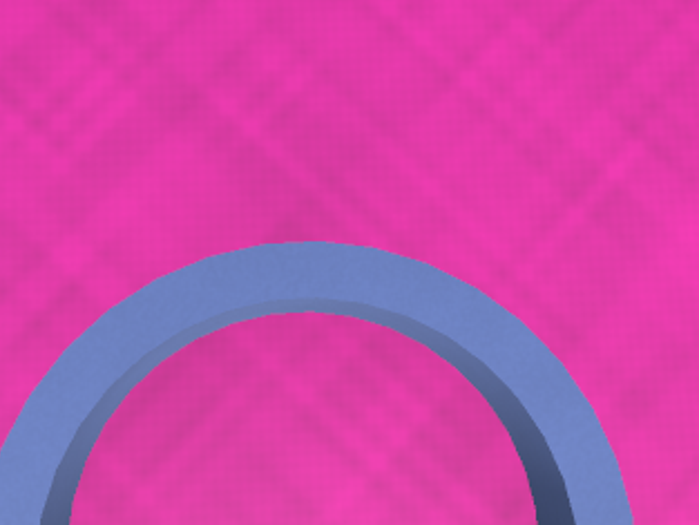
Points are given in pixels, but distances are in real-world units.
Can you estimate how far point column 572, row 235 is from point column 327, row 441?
approximately 0.054 m
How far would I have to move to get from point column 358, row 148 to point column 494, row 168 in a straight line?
approximately 0.024 m
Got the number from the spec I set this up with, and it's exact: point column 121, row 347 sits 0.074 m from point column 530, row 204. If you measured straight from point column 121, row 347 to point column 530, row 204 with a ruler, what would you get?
0.074 m
